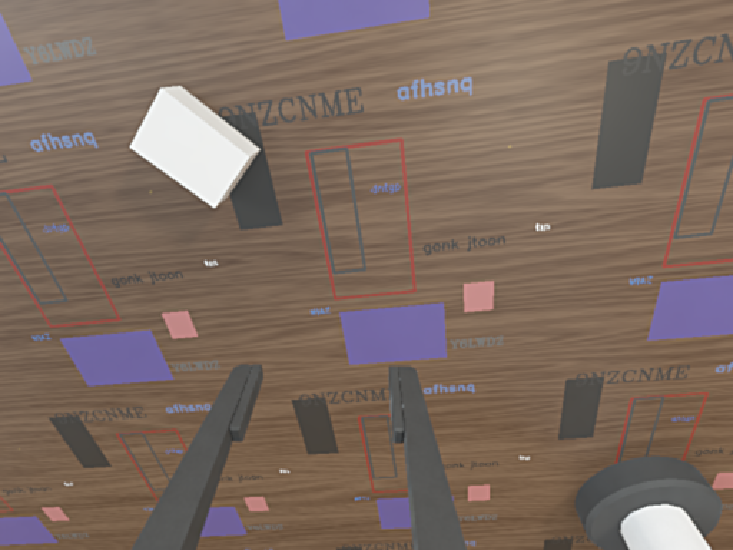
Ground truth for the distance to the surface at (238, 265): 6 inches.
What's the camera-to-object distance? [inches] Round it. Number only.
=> 6
